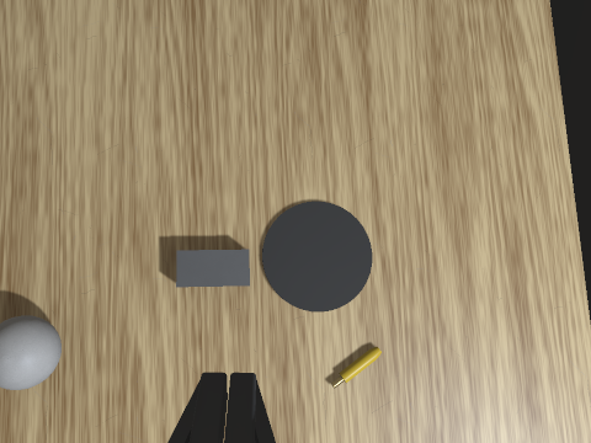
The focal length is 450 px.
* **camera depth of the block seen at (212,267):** 368 mm.
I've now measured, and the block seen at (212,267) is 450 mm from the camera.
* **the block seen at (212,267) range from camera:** 450 mm.
